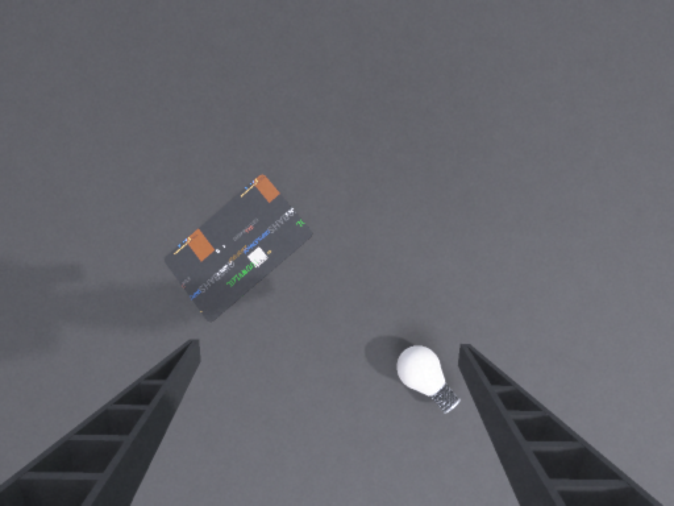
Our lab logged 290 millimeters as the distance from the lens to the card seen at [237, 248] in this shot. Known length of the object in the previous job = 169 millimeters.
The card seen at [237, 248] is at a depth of 290 millimeters.
